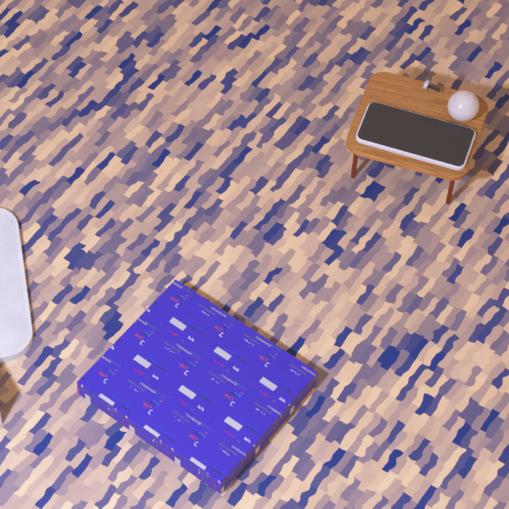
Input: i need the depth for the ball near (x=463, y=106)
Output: 2.3 m.
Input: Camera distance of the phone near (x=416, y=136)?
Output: 2.31 m.
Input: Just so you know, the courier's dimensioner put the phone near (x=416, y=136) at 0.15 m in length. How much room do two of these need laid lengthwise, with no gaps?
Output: 0.3 m.
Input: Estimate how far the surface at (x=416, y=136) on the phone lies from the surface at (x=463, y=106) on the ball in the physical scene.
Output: 0.07 m.
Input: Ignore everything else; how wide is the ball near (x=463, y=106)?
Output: 0.04 m.
